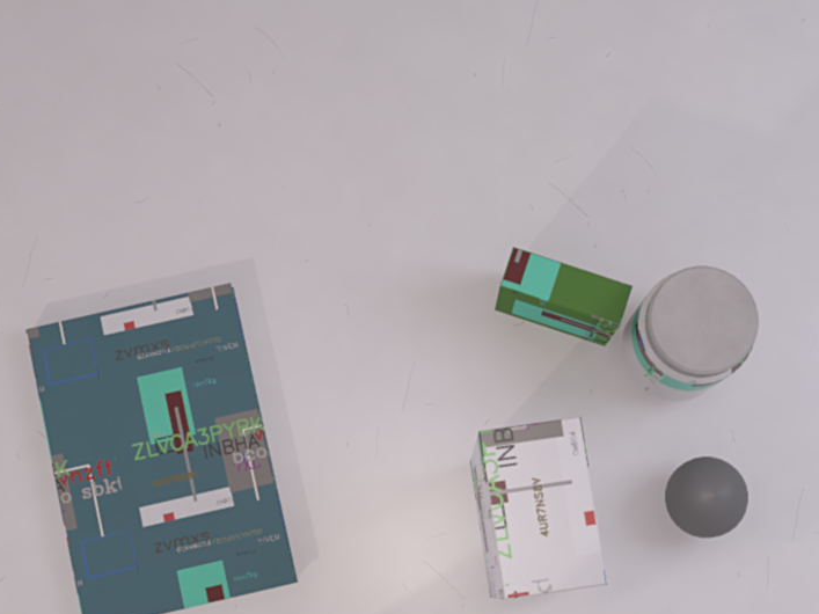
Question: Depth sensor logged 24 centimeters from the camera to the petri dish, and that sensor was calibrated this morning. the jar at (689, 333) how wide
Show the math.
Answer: Distance ≈ 77.3 cm
Edges: (648, 293), (730, 375)
Size in pixels = sqrt((730 - 648)^2 + (375 - 293)^2) = 116 px
Focal length ≈ 1190 px
Real size = distance * size in pixels / focal length = 77.3 * 116 / 1190 = 7.5 cm
